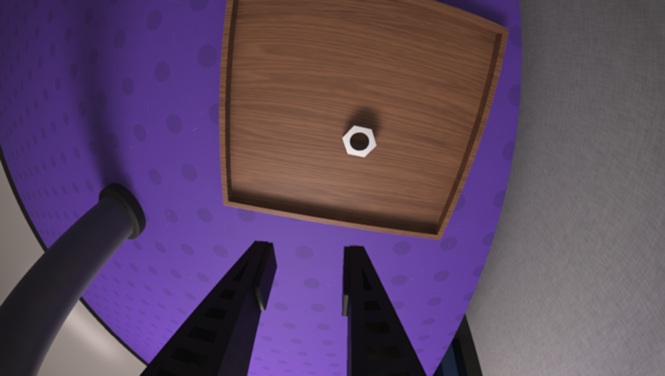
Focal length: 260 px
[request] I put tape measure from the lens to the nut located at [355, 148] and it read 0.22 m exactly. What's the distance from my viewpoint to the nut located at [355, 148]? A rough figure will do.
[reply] 0.22 m
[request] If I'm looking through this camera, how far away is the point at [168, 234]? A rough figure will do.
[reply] 0.31 m
